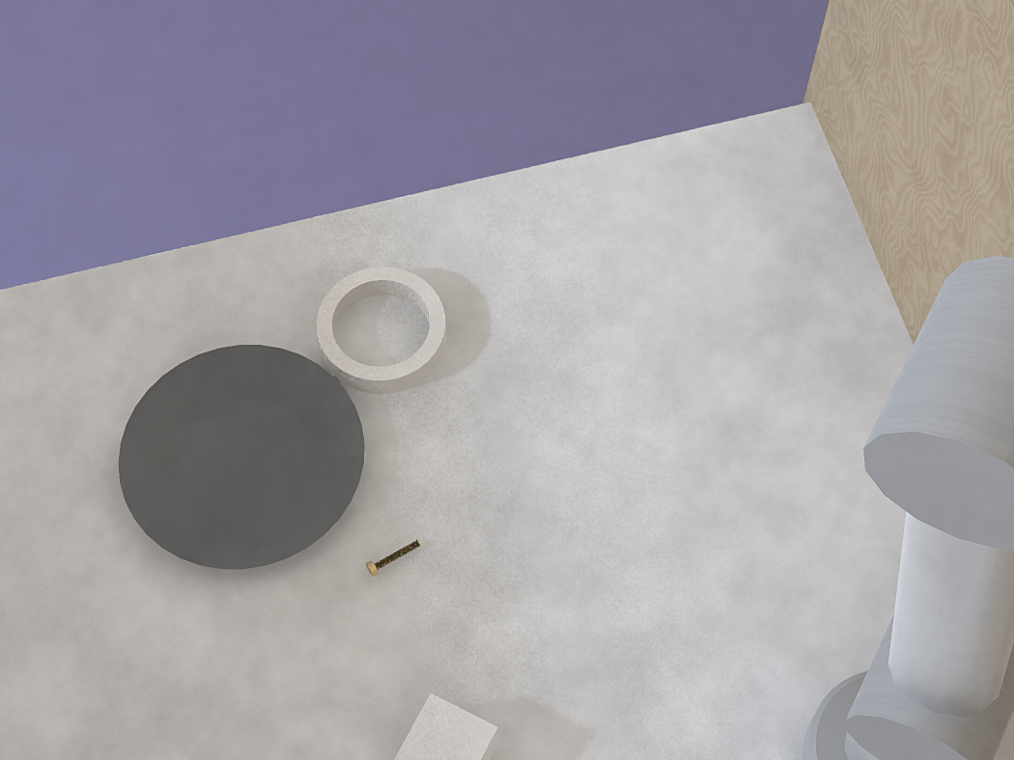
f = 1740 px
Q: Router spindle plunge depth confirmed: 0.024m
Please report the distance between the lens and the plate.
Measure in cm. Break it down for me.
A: Actual size ≈ 18.3 cm
Opposite edges: (119, 456), (363, 456)
Apparent size = 363 - 119 = 244 px
Depth = focal length × actual size / apparent size = 1740 × 18.3 / 244 = 130.5 cm
